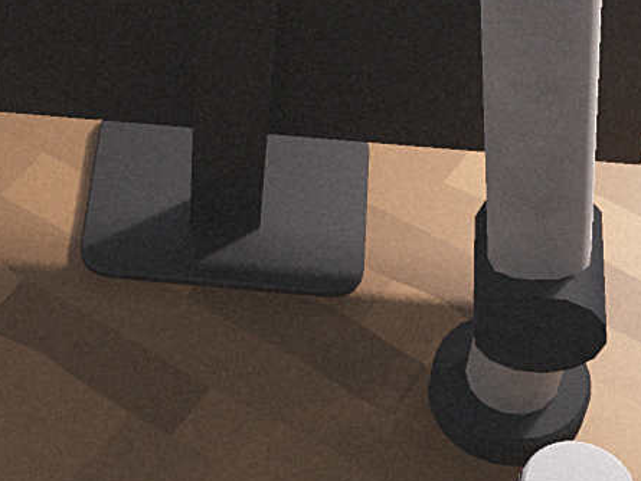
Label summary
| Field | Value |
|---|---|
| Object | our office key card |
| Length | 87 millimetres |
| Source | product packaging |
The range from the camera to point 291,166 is 1520 millimetres.
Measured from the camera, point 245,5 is 1284 millimetres away.
